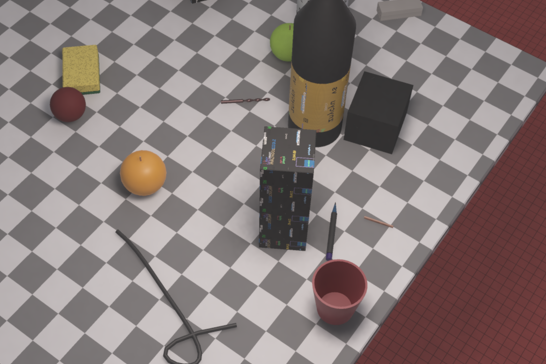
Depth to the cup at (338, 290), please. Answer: about 120.4 centimeters
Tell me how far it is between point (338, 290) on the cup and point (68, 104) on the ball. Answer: about 51.7 centimeters
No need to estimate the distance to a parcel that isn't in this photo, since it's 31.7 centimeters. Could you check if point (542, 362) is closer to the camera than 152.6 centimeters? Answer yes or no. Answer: no
